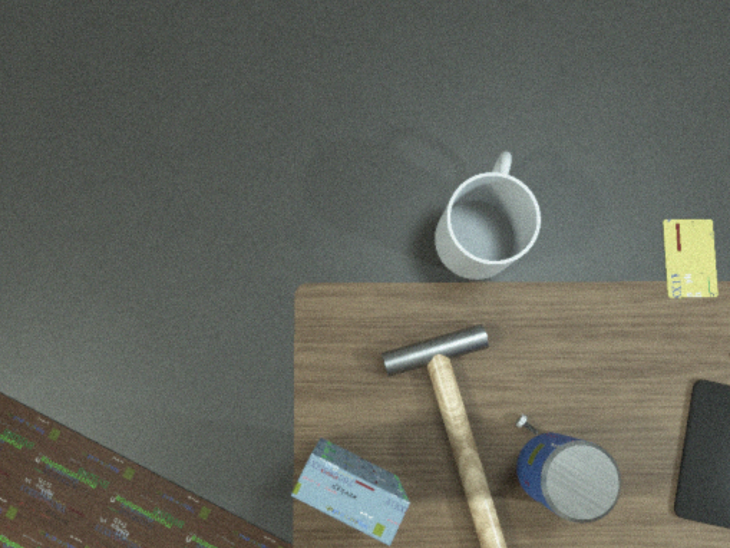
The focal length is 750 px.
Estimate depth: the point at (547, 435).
76.4 cm
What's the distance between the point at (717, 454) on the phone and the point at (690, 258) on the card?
20.9 cm
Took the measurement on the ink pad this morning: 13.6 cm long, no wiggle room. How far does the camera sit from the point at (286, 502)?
77.6 cm
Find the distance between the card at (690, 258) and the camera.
81.7 cm
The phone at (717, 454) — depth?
78.1 cm
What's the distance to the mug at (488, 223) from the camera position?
81.7 cm
